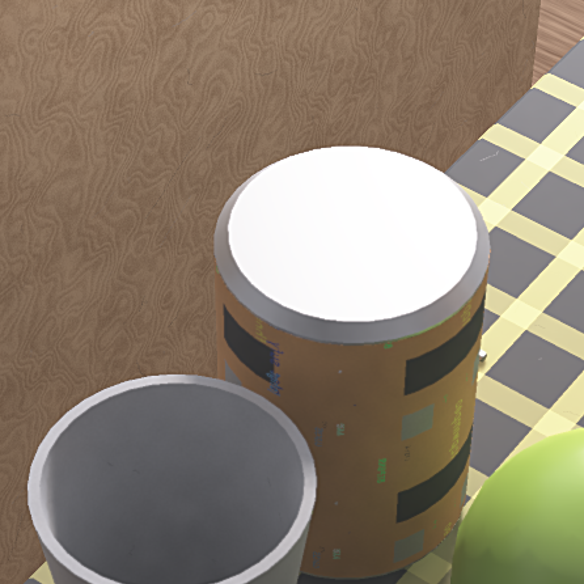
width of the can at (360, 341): 2.8 inches.
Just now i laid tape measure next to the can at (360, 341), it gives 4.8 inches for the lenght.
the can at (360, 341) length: 4.8 inches.
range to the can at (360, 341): 21.5 inches.
